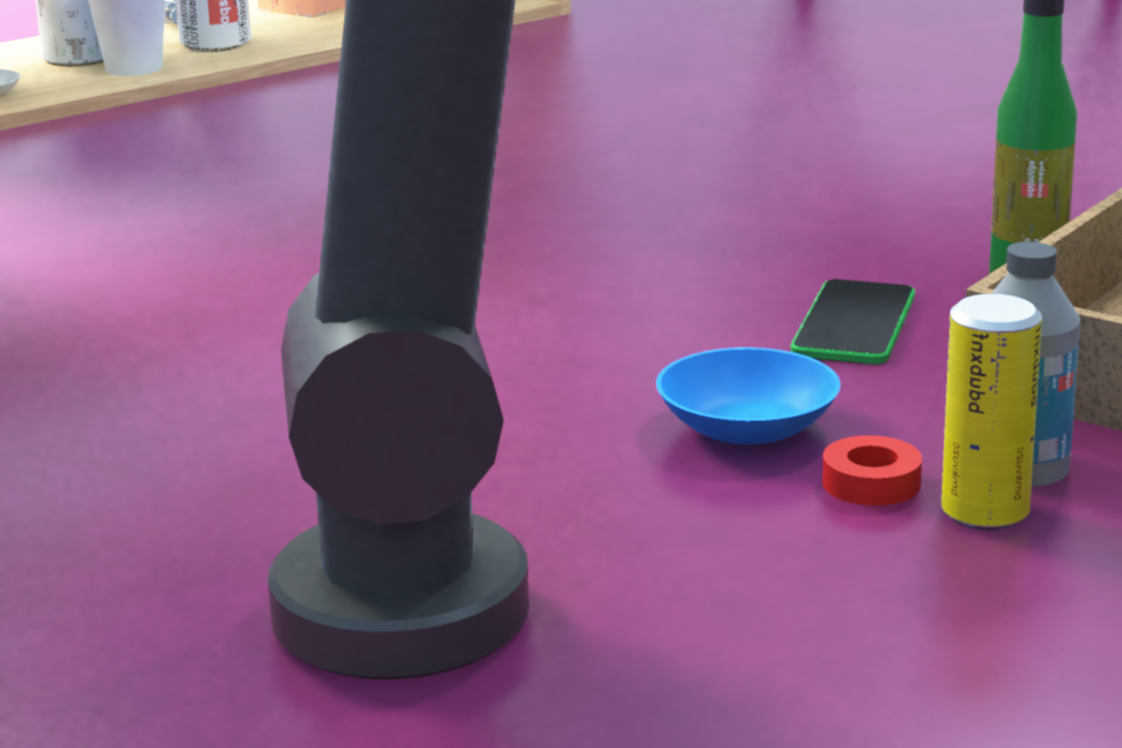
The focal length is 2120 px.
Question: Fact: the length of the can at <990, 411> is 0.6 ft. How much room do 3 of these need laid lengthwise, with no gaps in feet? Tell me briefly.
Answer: That would be 1.8 ft.

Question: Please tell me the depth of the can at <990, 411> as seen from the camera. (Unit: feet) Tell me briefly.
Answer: That's 5.3 ft.

